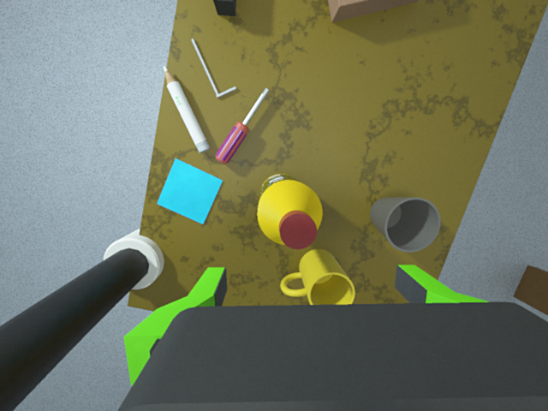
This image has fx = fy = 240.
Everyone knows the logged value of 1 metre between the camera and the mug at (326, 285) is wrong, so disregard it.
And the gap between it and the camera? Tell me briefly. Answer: 0.417 metres.
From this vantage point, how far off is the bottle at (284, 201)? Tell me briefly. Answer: Around 0.225 metres.
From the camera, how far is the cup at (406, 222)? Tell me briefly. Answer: Depth: 0.397 metres.
